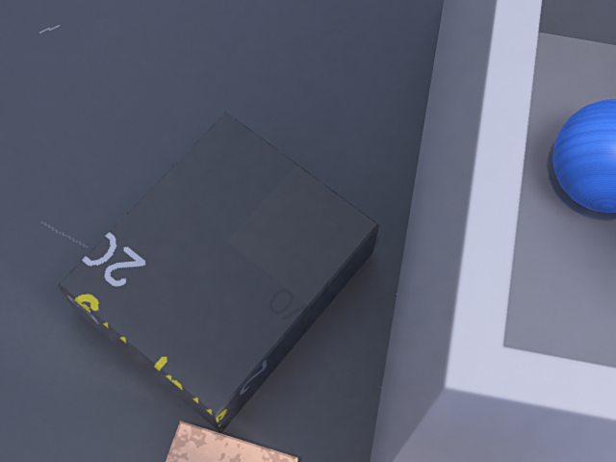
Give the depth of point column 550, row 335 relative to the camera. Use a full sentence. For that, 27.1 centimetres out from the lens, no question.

The camera sees point column 550, row 335 at a depth of 27.1 centimetres.

